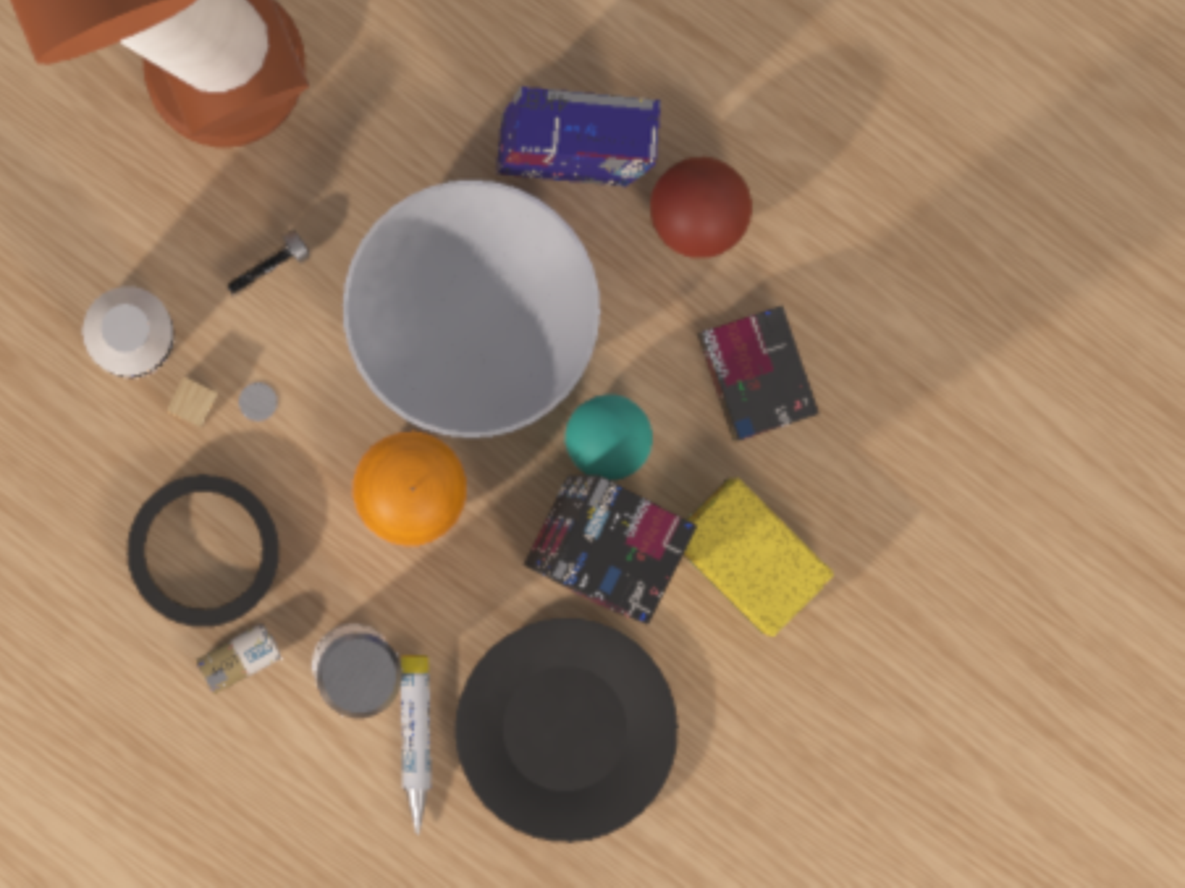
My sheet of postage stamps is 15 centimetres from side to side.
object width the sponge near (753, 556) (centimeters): 6
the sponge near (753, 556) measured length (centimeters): 9
